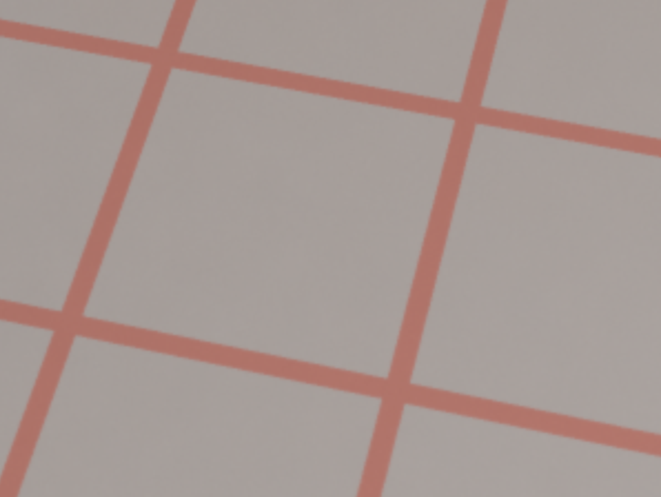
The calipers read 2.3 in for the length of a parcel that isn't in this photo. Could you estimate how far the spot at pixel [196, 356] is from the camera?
Looks like 11.6 in.
